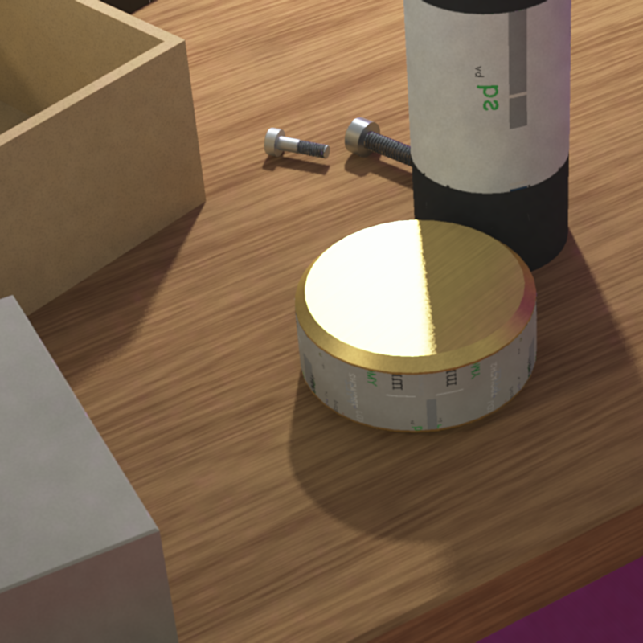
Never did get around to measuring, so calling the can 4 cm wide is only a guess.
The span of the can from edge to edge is 8.3 cm.
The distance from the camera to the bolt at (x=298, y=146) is 80.6 cm.
